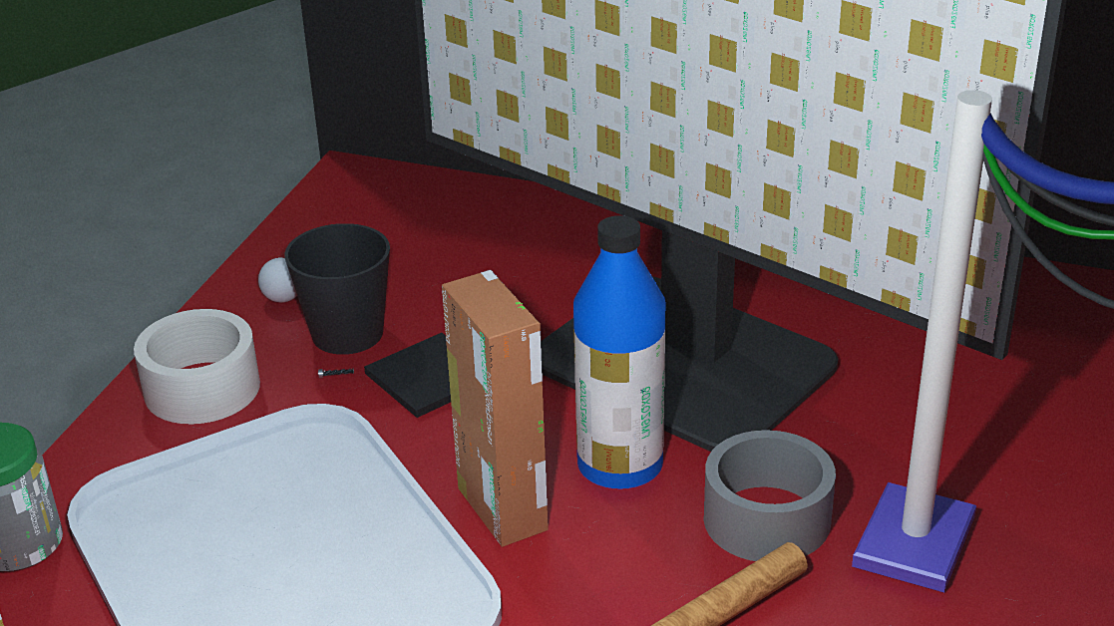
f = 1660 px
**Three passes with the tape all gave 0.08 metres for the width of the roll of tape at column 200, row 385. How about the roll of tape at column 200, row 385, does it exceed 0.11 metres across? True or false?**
False

